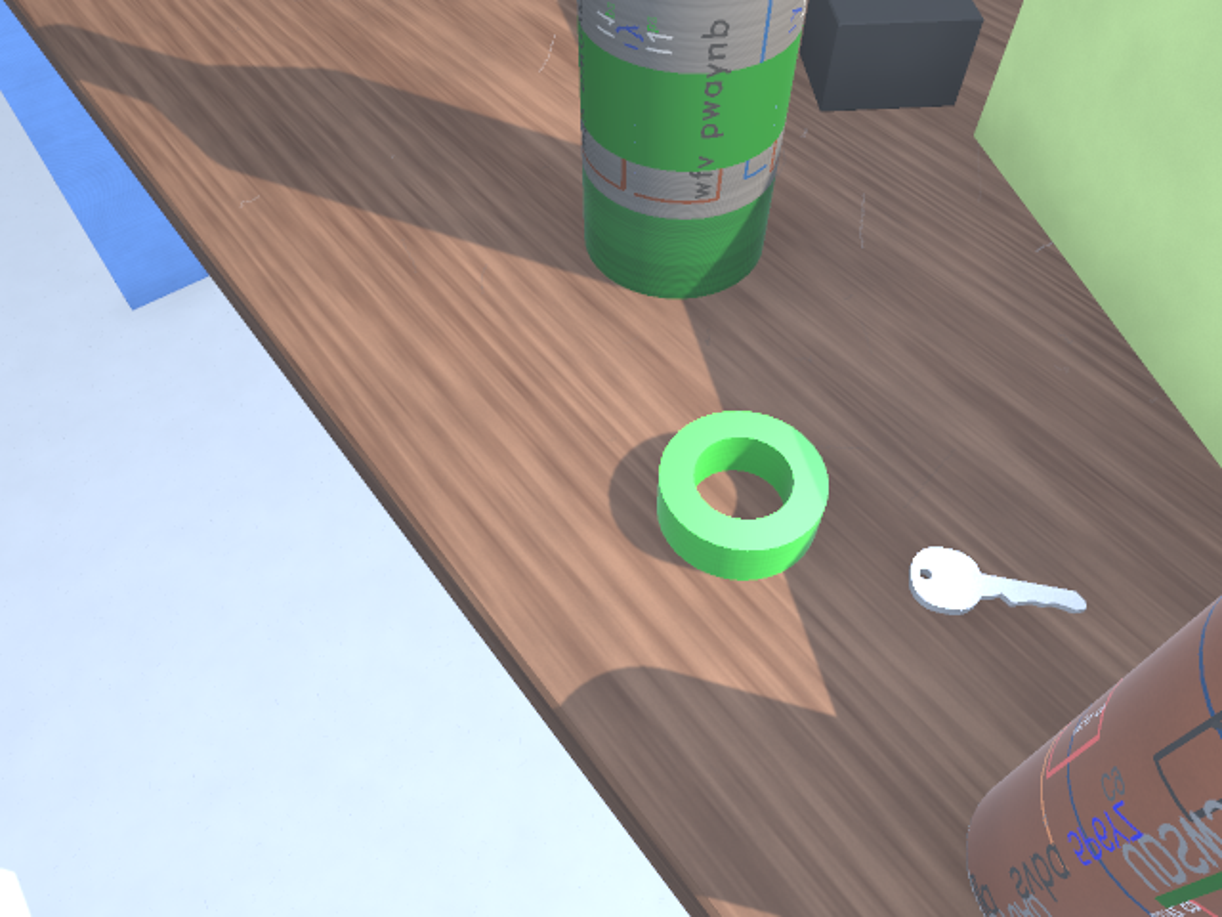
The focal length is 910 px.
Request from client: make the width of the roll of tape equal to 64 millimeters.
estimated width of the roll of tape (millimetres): 52
